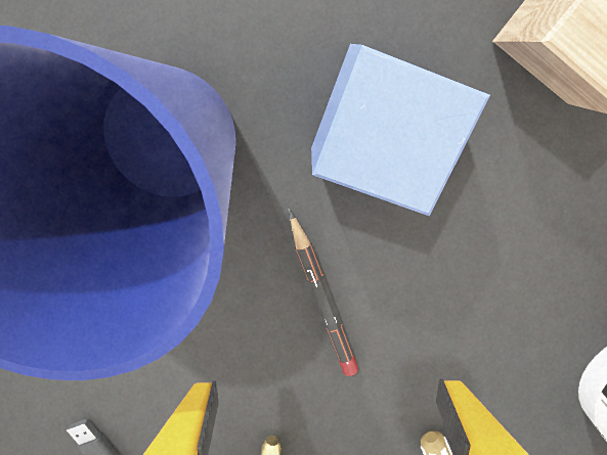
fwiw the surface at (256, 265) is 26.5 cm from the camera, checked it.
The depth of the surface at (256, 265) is 26.5 cm.
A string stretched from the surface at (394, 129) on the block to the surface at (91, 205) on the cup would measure 14.1 cm.
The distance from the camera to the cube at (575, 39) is 16.9 cm.
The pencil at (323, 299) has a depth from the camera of 26.2 cm.
